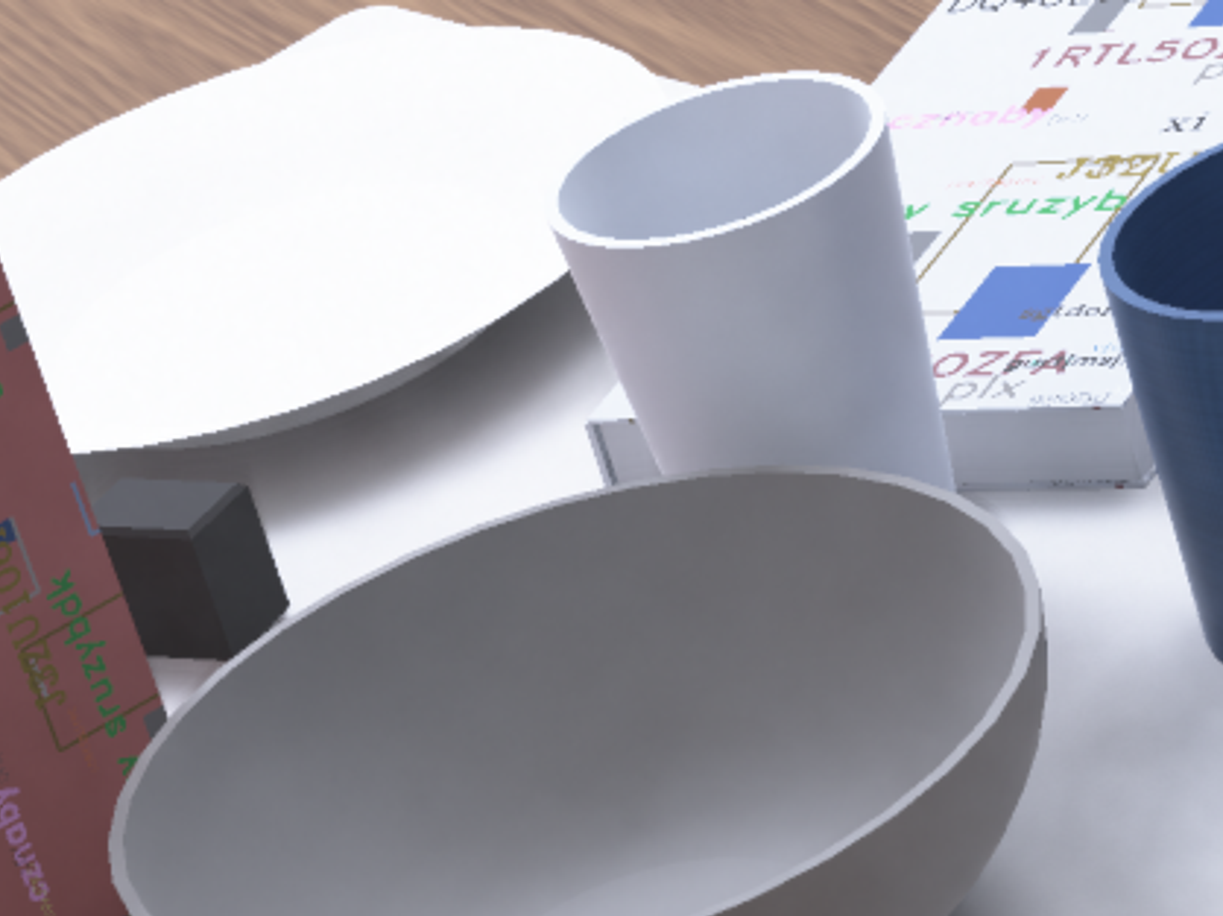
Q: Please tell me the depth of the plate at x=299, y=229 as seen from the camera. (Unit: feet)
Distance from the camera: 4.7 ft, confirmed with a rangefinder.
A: 4.7
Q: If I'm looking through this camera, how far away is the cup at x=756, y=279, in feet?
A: 3.9
